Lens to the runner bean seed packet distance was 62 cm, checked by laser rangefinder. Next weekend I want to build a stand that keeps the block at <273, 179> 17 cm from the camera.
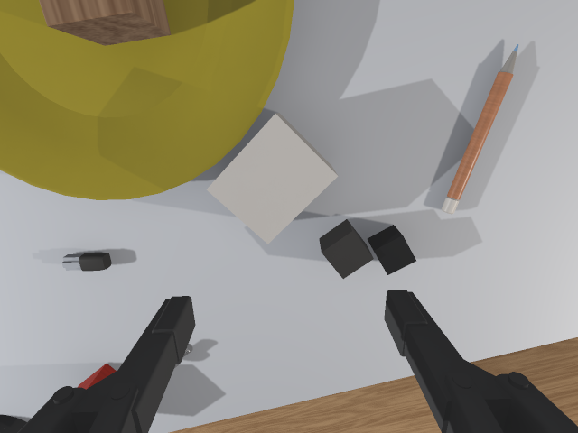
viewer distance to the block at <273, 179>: 20 cm.
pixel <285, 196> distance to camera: 21 cm.
